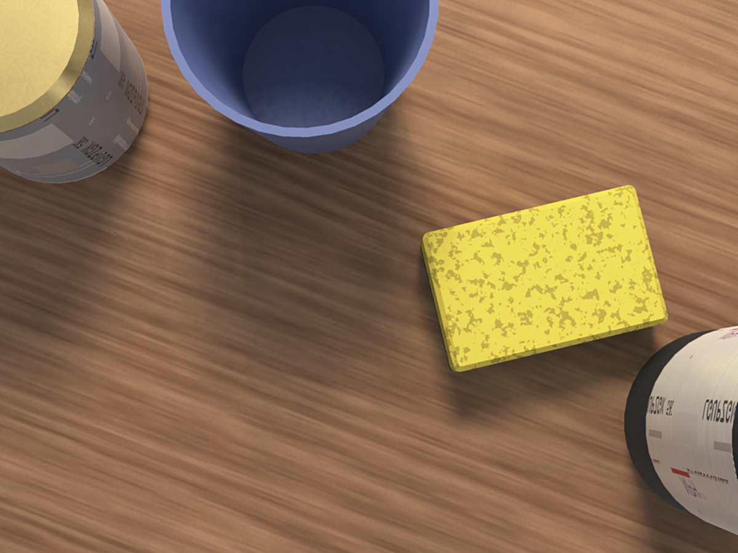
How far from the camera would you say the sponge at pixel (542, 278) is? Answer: 48.1 centimeters
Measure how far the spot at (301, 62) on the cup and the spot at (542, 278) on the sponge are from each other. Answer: 13.4 centimeters
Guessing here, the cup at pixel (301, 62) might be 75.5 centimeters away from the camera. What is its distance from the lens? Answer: 51.3 centimeters
